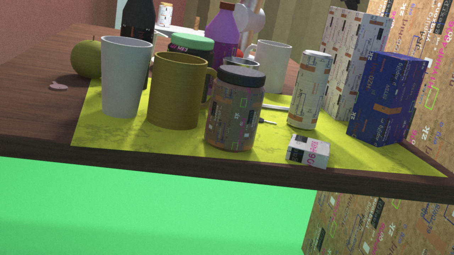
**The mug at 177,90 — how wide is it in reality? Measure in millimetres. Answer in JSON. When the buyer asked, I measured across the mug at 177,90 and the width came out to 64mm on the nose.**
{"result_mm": 64}

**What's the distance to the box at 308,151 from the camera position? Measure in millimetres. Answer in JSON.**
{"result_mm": 493}

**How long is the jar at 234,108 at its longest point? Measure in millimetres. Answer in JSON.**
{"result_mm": 98}

